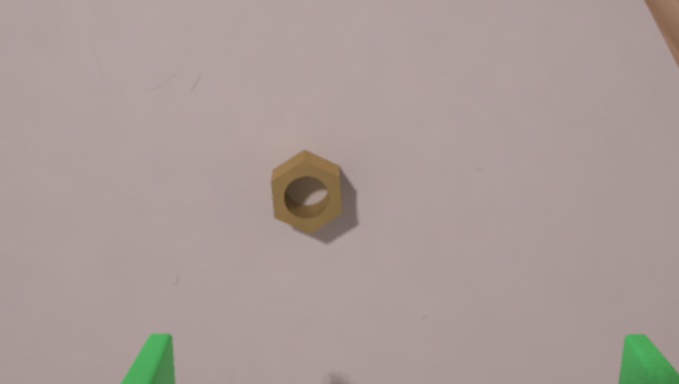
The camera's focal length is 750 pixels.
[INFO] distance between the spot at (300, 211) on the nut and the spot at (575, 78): 0.074 m
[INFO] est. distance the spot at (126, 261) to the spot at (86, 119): 0.037 m
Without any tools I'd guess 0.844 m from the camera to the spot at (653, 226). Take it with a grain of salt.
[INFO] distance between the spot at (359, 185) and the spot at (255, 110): 0.031 m
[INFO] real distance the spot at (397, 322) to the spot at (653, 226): 0.071 m
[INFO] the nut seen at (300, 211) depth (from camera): 0.182 m
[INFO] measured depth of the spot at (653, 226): 0.192 m
